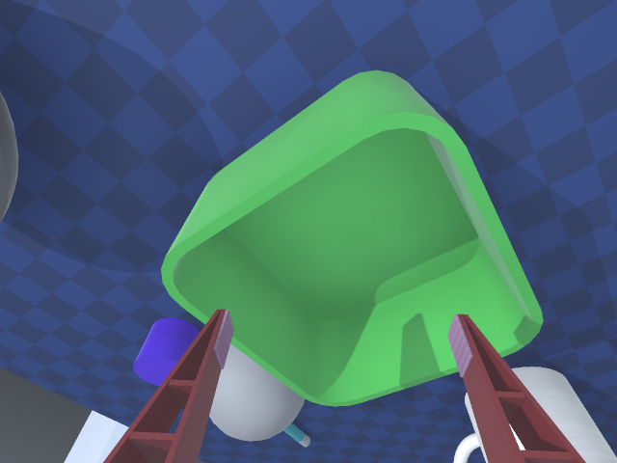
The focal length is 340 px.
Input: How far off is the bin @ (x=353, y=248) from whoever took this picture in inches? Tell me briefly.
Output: That's 7.5 inches.
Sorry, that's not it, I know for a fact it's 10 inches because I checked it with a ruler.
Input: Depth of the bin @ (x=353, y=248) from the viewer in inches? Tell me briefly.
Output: I'll go with the given 10 inches.
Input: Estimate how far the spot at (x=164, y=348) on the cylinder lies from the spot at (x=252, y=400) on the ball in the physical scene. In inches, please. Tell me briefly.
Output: It comes to 3.7 inches.
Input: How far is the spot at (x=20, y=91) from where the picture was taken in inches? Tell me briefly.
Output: It's 7.8 inches away.
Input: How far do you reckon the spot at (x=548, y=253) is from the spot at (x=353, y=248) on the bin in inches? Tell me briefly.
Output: I get 5.9 inches.
